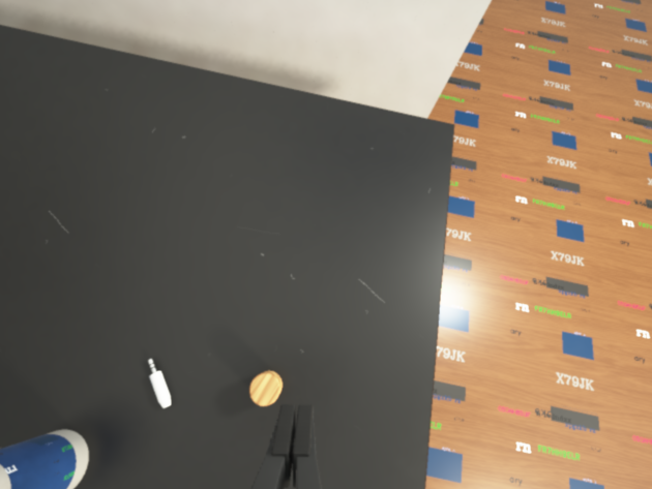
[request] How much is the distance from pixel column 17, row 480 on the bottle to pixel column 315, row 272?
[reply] I get 10.2 inches.
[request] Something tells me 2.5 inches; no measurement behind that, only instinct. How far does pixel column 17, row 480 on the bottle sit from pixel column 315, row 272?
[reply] Close to 10.2 inches.
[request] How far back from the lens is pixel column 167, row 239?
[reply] It's about 12.7 inches away.
